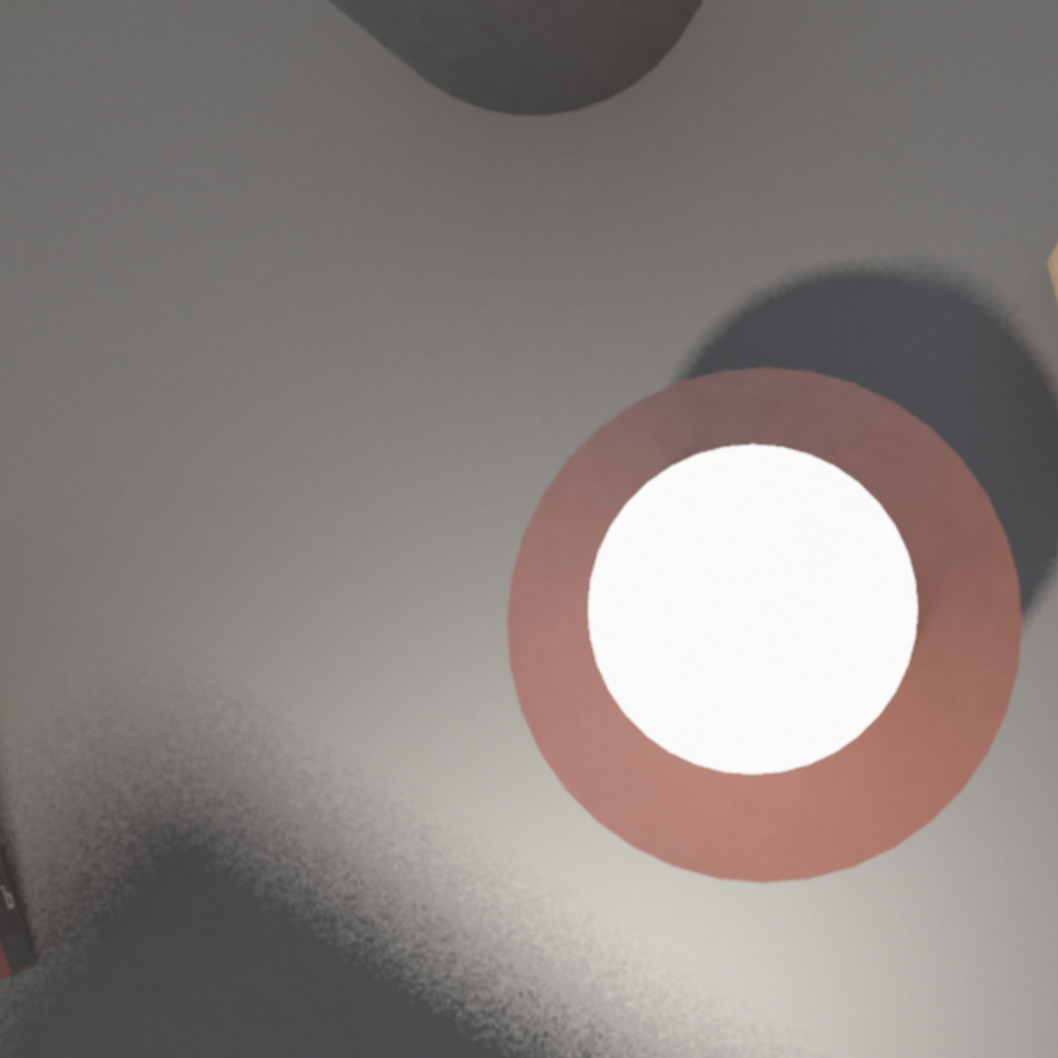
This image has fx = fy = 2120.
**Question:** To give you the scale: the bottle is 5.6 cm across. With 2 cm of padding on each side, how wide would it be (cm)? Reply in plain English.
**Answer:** That comes to 9.6 cm.

